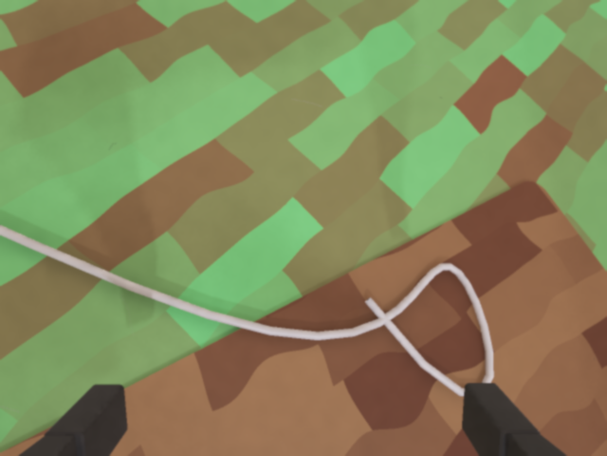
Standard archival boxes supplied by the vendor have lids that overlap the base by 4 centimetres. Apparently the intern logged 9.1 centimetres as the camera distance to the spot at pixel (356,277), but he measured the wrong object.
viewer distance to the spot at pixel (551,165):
24.9 centimetres
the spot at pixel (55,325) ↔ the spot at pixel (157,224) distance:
5.7 centimetres
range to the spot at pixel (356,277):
18.2 centimetres
